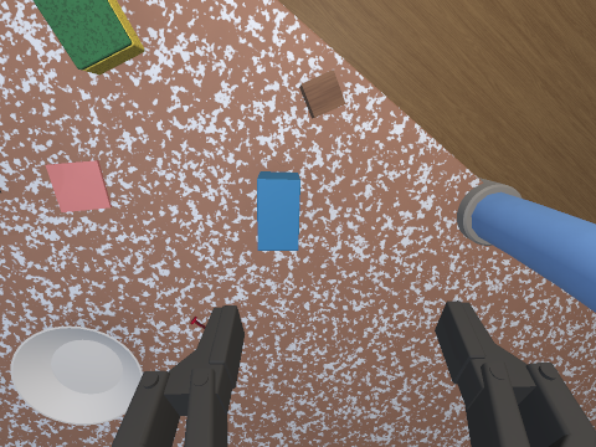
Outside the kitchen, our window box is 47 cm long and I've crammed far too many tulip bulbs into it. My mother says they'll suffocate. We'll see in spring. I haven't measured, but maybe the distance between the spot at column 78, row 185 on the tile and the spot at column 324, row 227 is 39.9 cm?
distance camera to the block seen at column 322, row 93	34.7 cm
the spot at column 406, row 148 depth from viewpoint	40.7 cm
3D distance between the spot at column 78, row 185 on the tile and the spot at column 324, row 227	31.4 cm
